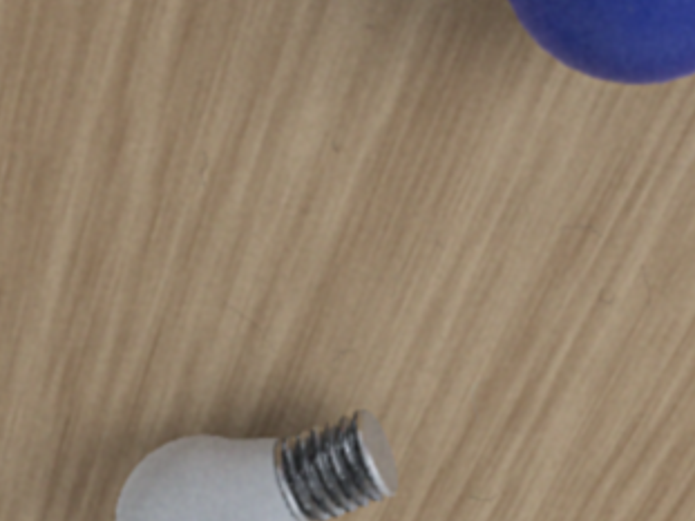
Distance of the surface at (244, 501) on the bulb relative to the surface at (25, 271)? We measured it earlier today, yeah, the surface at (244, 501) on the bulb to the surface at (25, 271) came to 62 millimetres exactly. 62 millimetres
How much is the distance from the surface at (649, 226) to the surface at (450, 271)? 40 millimetres
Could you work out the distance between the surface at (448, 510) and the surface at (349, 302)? 58 millimetres
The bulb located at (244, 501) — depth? 198 millimetres
